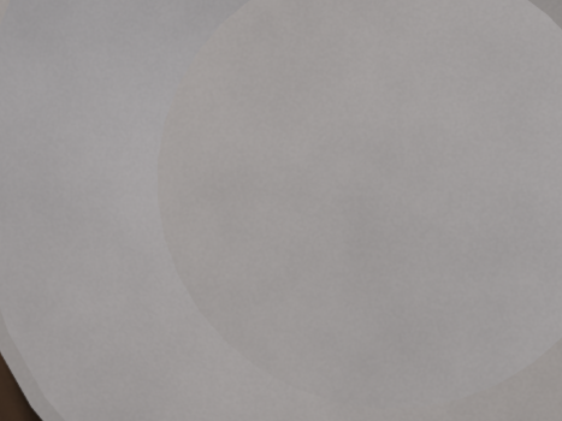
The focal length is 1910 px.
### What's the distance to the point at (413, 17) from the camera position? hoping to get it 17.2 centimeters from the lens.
38.2 centimeters.

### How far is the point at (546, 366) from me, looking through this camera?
36.4 centimeters.

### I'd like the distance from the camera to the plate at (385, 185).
37.4 centimeters.

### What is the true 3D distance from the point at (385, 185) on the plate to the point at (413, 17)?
3.5 centimeters.

